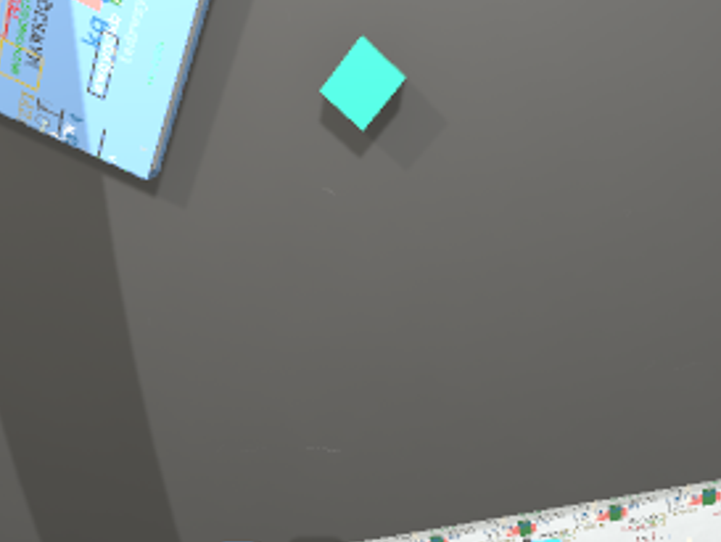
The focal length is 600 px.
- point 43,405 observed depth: 403 mm
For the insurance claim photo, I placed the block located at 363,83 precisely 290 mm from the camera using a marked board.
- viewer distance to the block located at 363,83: 290 mm
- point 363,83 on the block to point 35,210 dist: 191 mm
